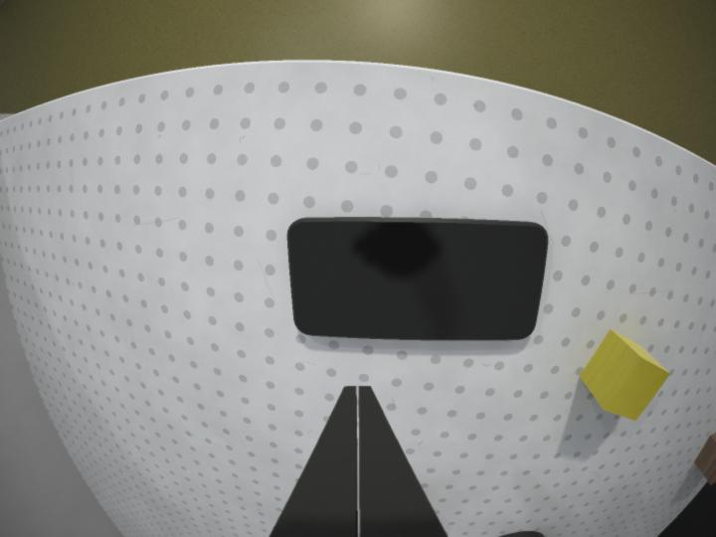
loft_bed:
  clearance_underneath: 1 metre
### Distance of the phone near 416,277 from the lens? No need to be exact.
0.18 metres from the camera.

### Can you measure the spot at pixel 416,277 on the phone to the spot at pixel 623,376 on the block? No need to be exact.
0.14 metres

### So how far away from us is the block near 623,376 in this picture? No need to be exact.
Around 0.15 metres.

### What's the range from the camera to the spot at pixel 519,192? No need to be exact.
Maybe 0.16 metres.

